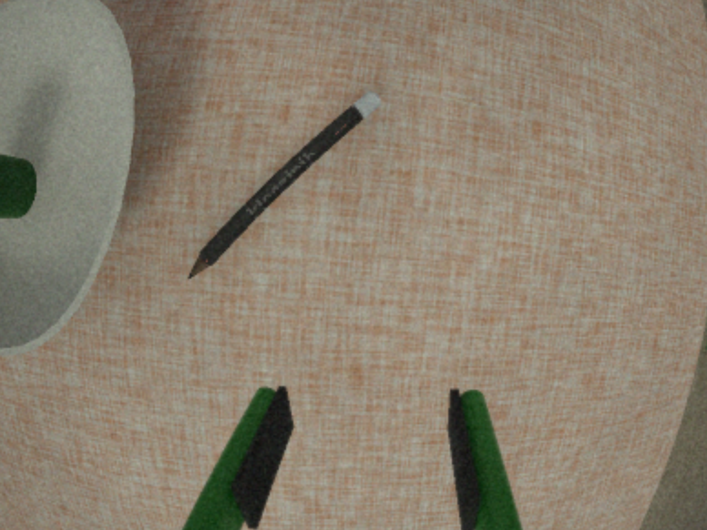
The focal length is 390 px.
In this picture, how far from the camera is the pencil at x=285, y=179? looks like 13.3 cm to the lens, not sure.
Approximately 13.7 cm.
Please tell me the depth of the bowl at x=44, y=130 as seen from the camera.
Approximately 12.8 cm.
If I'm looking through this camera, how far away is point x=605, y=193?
Approximately 15.5 cm.
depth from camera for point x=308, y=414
Approximately 15.3 cm.
